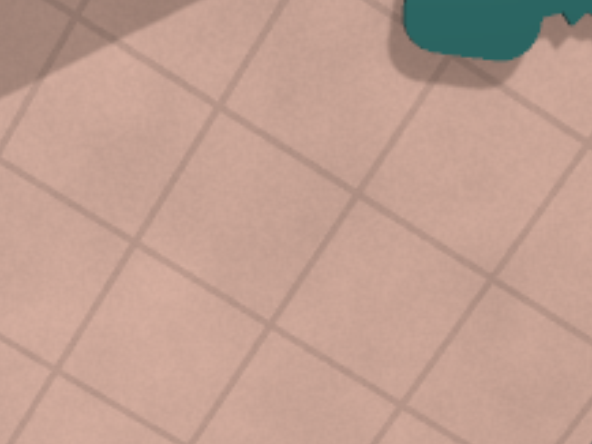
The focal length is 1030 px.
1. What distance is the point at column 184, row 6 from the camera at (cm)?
15.5 centimeters.
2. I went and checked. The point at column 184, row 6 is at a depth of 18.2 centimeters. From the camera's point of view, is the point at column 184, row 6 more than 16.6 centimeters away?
Yes.
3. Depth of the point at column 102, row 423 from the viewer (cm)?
19.7 centimeters.
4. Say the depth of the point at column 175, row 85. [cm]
18.5 centimeters.
